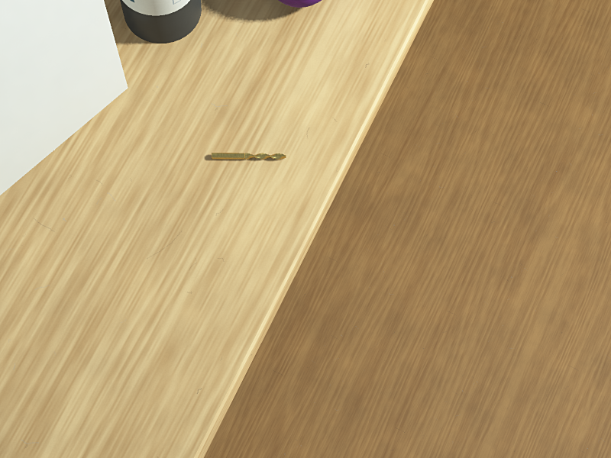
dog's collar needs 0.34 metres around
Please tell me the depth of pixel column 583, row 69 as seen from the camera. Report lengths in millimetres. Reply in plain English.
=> The camera depth at pixel column 583, row 69 is 1809 millimeters.
